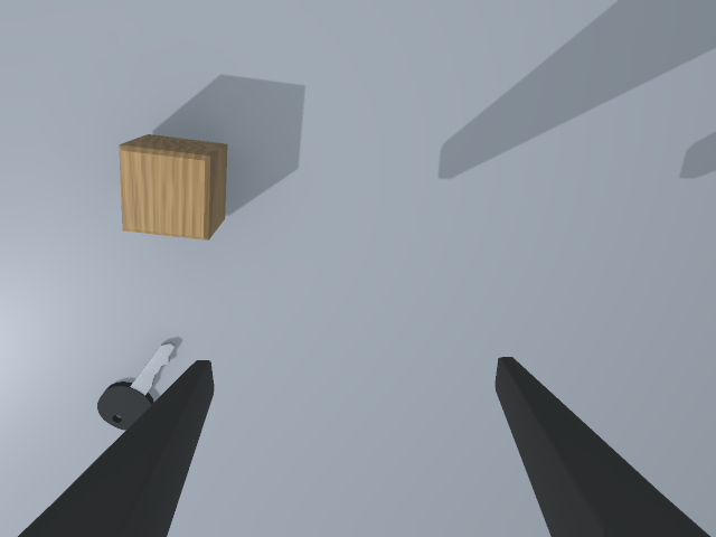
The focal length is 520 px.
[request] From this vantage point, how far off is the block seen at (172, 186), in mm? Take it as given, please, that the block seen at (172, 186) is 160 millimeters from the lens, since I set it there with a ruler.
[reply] 160 millimeters
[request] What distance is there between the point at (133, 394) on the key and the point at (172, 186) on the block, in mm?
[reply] 103 millimeters
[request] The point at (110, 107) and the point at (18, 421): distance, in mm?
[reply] 144 millimeters
